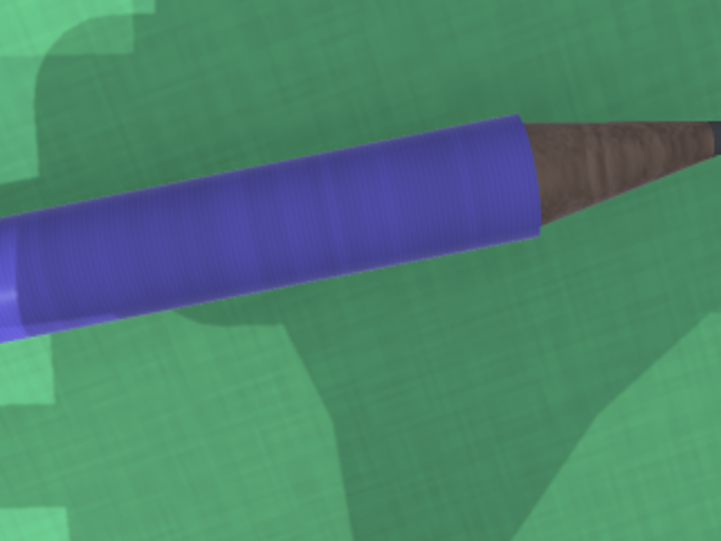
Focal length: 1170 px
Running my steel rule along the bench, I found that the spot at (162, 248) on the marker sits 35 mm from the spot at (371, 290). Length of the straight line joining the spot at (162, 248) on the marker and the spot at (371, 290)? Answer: 35 mm
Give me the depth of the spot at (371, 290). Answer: around 175 mm
